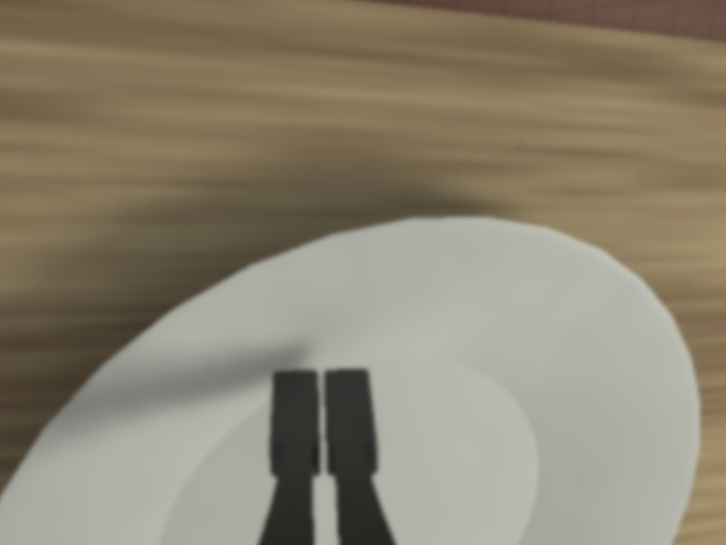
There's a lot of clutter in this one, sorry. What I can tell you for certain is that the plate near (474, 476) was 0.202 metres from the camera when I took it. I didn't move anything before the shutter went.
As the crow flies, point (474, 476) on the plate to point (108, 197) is 0.121 metres.
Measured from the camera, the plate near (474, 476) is 0.202 metres away.
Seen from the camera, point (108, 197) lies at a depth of 0.137 metres.
